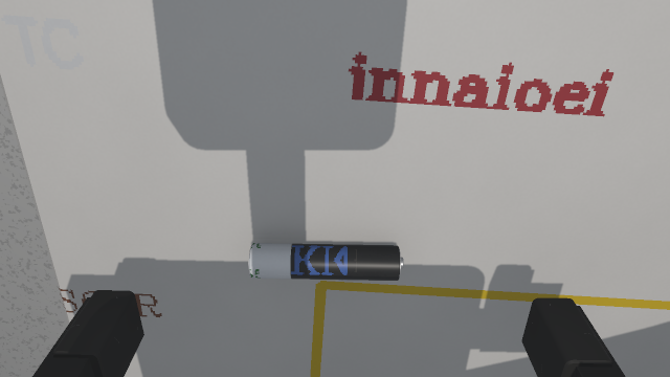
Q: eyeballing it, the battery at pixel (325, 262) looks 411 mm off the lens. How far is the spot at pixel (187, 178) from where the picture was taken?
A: Around 135 mm.
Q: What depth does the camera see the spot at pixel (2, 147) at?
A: Around 874 mm.
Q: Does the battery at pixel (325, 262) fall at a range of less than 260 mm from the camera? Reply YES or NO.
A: YES.
